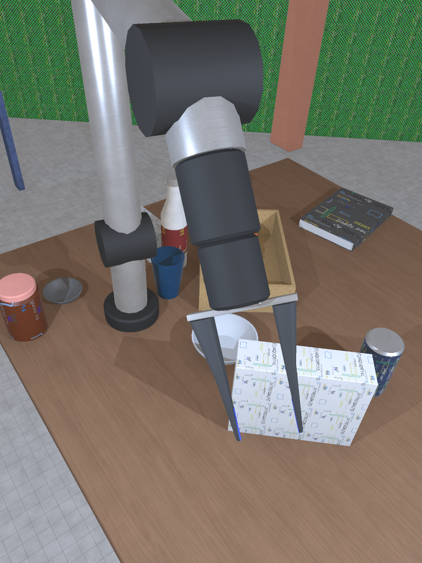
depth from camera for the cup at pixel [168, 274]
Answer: 96.4 centimeters
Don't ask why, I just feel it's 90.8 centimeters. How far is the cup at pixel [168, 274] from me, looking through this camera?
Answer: 96.4 centimeters
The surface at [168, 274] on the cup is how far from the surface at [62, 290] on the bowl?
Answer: 24.9 centimeters
